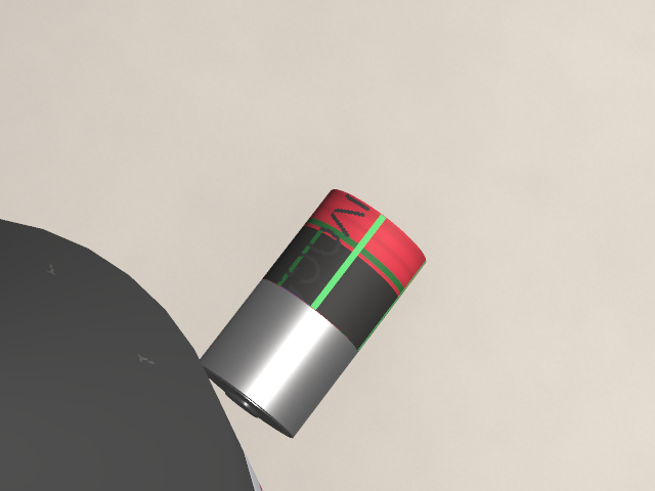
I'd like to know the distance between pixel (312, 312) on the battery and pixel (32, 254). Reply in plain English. From pixel (312, 312) on the battery to pixel (32, 254) it is 21.6 centimetres.
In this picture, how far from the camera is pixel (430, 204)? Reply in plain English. In camera coordinates, pixel (430, 204) has a depth of 52 centimetres.
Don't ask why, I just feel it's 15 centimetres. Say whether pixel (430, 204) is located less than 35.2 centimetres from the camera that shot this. no
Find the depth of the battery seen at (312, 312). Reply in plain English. The battery seen at (312, 312) has a depth from the camera of 47.9 centimetres.
